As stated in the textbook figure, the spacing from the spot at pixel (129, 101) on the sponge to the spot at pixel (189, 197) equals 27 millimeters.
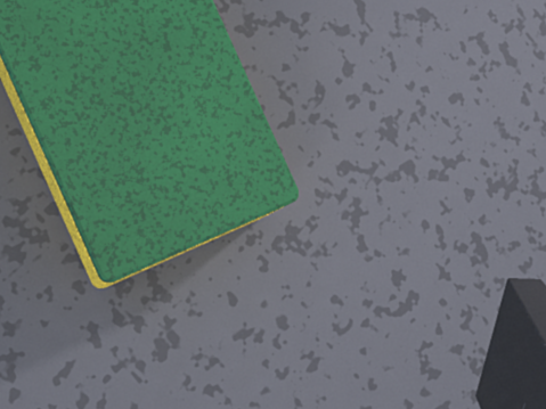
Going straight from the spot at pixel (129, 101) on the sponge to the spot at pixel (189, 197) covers 27 millimeters.
